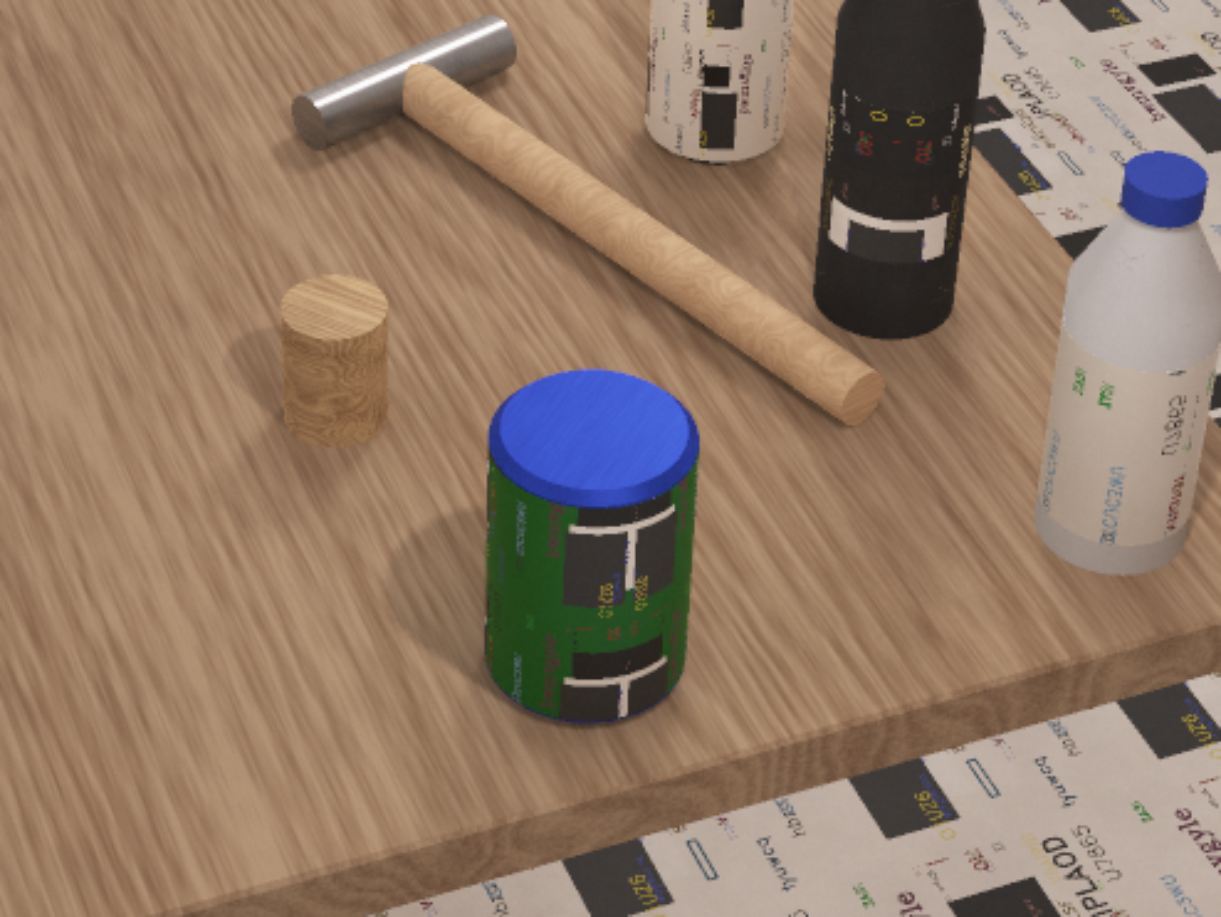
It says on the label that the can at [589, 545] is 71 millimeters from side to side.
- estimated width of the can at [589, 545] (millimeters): 71
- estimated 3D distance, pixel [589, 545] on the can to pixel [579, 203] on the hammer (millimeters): 303
